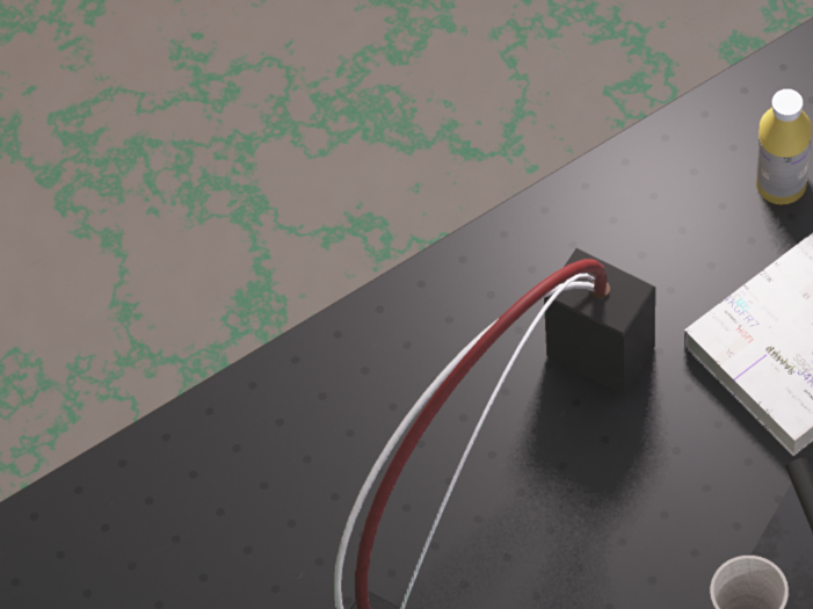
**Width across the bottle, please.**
about 0.05 meters

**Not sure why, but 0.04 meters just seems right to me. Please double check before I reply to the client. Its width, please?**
about 0.05 meters

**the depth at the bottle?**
about 3.43 meters

